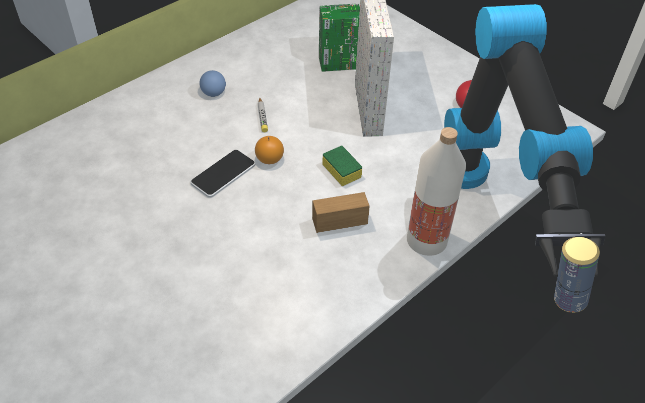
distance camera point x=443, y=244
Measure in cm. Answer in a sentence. Its depth is about 147 cm.
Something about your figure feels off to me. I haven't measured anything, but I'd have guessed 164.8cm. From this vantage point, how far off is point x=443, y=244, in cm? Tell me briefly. About 147 cm from the camera.
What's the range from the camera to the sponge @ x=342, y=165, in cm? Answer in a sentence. The camera is 160.4 cm from the sponge @ x=342, y=165.
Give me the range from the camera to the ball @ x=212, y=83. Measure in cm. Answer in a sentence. The depth is 176.5 cm.
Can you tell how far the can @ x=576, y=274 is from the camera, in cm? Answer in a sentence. I'd say 105.2 cm.
